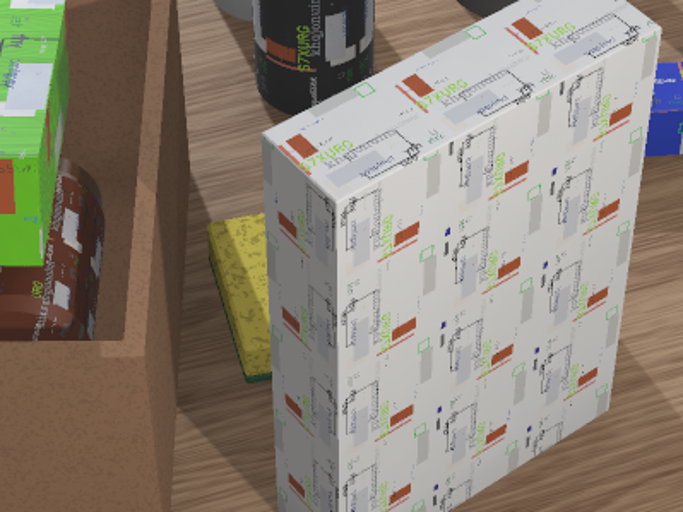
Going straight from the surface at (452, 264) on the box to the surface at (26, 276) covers 22cm.
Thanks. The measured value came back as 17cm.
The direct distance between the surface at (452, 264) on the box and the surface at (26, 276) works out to 17cm.
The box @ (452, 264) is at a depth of 77cm.
